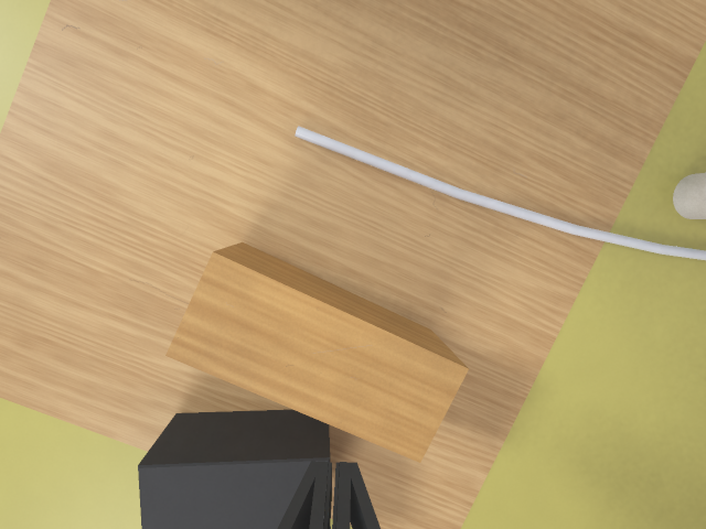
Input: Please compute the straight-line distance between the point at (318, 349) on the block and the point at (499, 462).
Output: Roughly 5.7 inches.
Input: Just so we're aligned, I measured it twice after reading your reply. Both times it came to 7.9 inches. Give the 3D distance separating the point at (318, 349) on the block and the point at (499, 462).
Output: No need to estimate: it's 7.9 inches.
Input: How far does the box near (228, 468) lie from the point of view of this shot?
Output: 9.6 inches.
